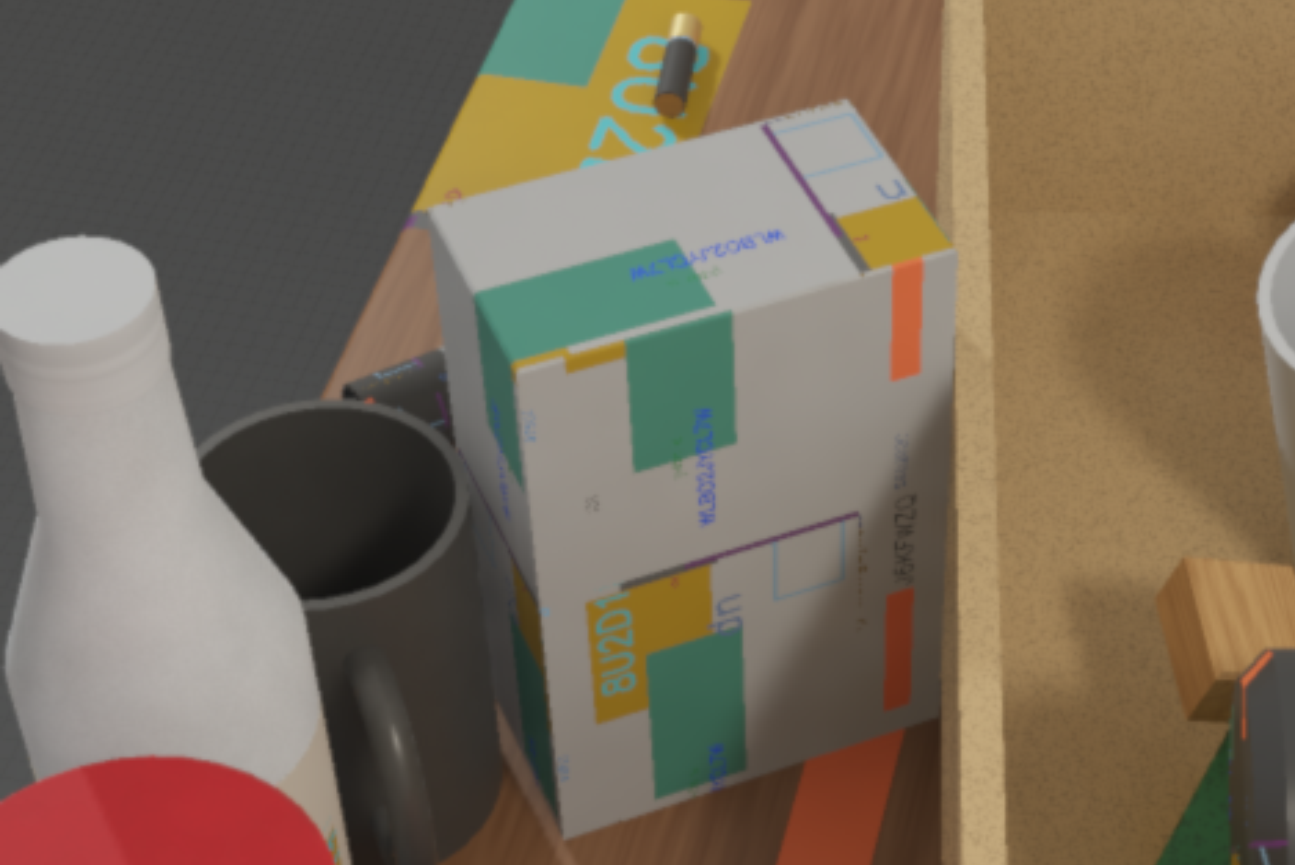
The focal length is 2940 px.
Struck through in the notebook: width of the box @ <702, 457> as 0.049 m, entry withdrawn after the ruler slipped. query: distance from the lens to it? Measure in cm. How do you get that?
Actual size ≈ 11.5 cm
Opposite edges: (473, 506), (948, 431)
Size in pixels = √((948 − 473)² + (506 − 431)²) = 481 px
Distance = focal length × actual size ÷ size in pixels = 2940 × 11.5 ÷ 481 = 70.3 cm
